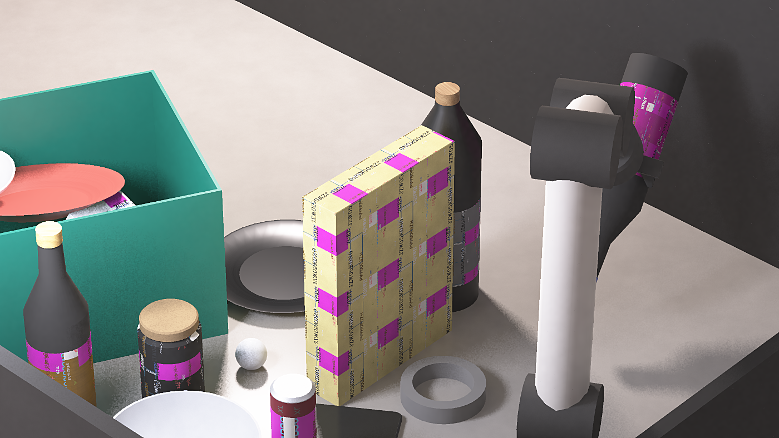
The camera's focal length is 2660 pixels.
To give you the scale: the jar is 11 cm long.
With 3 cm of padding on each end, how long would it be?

That comes to 17 cm.

